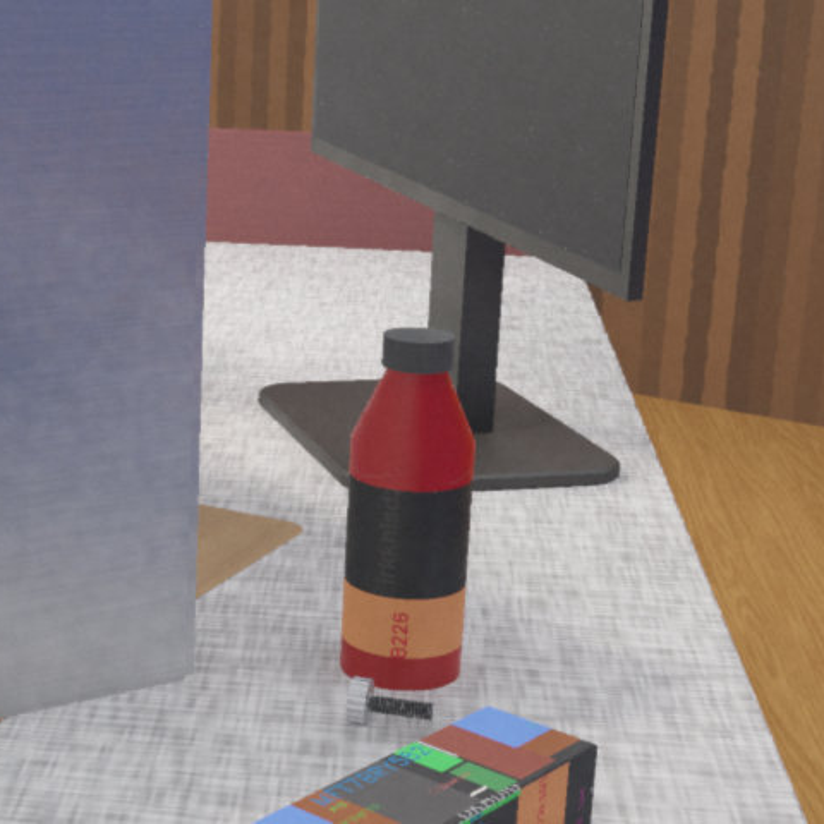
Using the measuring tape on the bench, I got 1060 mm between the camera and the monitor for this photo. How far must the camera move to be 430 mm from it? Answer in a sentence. That would be 630 mm.
